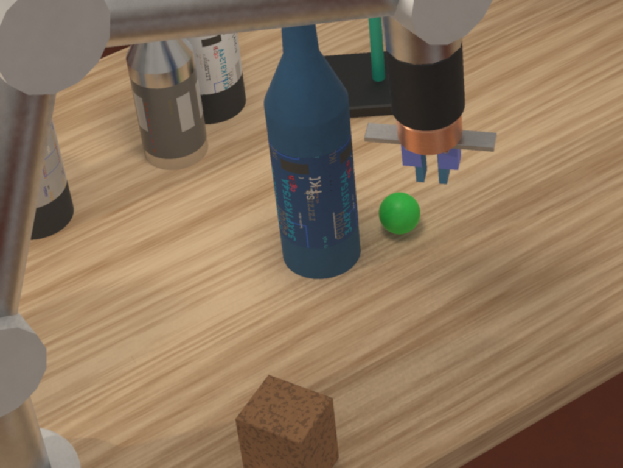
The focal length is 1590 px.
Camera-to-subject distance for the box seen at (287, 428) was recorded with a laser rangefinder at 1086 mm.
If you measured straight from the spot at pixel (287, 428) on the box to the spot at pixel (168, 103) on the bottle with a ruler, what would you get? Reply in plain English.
378 mm
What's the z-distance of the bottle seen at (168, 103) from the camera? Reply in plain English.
1355 mm from the camera.
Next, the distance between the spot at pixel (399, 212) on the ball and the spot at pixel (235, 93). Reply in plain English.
It comes to 230 mm.
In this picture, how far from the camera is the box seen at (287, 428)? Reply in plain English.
The depth is 1086 mm.
